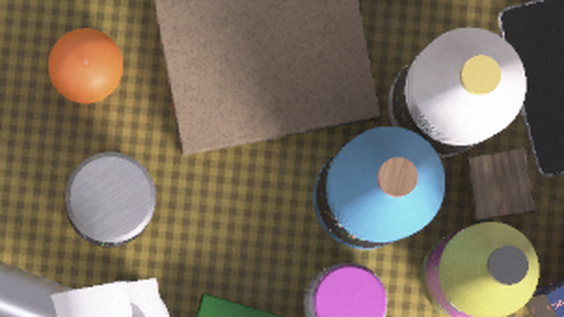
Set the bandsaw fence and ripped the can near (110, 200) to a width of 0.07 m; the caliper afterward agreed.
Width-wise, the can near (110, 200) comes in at 0.07 m.
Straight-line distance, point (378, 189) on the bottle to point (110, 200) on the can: 0.26 m.
